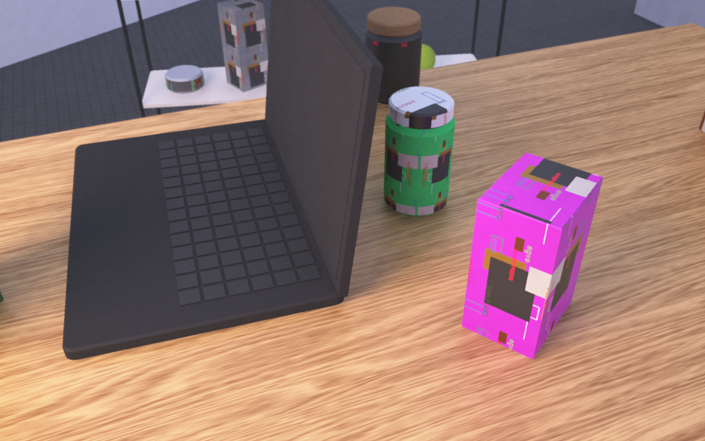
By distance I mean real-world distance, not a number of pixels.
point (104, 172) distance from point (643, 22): 317.3 cm
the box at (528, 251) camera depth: 43.7 cm
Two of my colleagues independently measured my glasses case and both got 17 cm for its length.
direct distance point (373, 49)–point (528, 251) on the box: 41.5 cm
